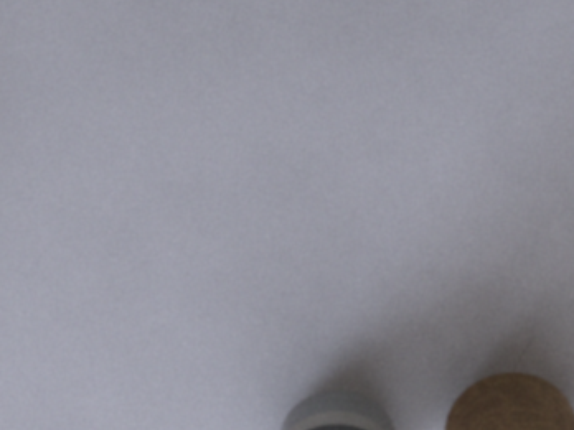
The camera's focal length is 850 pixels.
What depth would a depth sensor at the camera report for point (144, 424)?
Close to 31 cm.

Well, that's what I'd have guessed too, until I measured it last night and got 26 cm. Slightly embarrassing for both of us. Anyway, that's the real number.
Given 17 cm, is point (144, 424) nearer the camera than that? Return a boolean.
False

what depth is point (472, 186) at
It's 23 cm away.

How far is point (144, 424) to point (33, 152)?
9 cm

